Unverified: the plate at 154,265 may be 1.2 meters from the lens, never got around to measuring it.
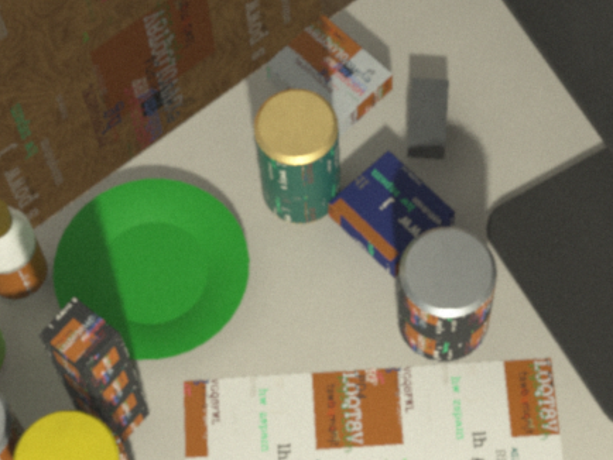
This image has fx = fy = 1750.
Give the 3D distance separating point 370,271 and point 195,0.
0.74 meters.
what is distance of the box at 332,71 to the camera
1.49 meters.
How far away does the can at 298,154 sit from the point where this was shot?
1.35 meters.
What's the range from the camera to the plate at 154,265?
1.45 meters.
